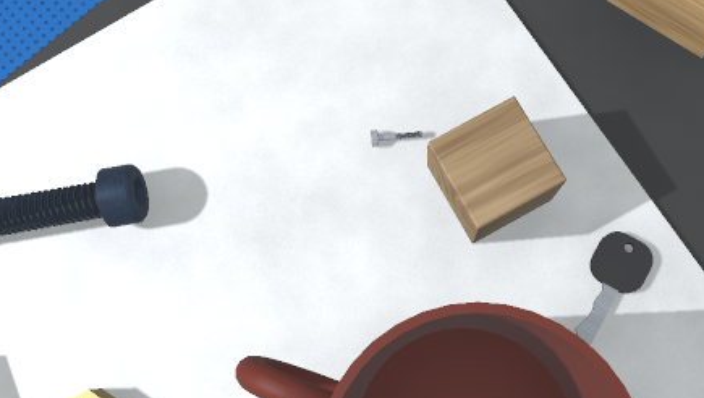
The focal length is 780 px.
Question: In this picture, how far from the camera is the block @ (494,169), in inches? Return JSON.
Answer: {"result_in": 11.4}

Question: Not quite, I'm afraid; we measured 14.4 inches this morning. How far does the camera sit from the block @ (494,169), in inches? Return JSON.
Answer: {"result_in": 14.4}

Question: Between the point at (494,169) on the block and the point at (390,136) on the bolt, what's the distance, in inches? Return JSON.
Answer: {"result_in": 2.8}

